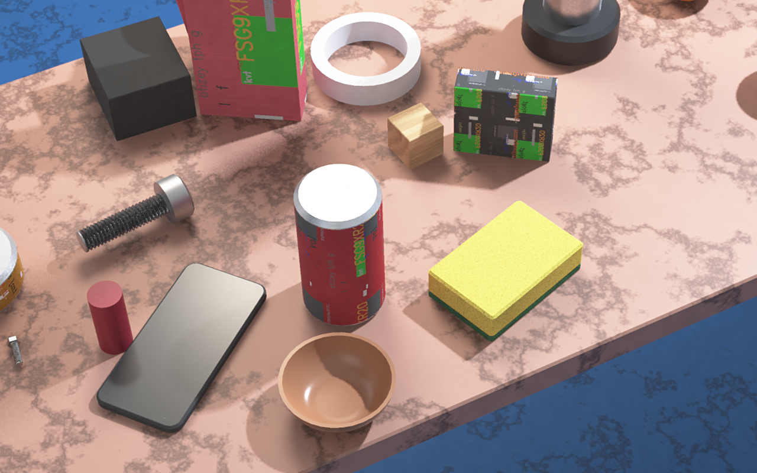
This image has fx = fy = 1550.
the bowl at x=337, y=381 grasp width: 8.7 cm
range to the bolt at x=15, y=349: 120.2 cm
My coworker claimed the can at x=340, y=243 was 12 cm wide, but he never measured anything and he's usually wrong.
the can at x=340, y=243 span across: 6.4 cm
